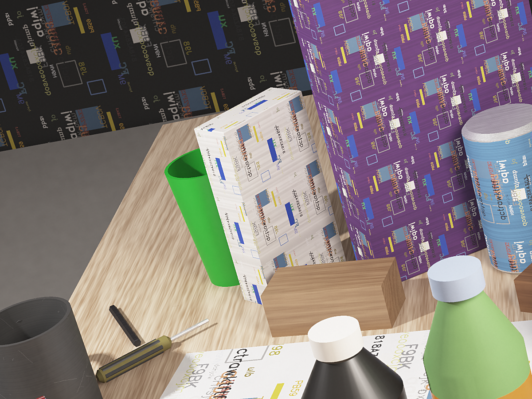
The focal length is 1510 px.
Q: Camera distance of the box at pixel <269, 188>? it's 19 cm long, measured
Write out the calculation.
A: Actual size ≈ 19.0 cm (from the question)
Edges: (244, 101), (293, 266)
Size in pixels = √((293 − 244)² + (266 − 101)²) = 172 px
Depth = focal length × actual size / size in pixels = 1510 × 19.0 / 172 = 166.8 cm
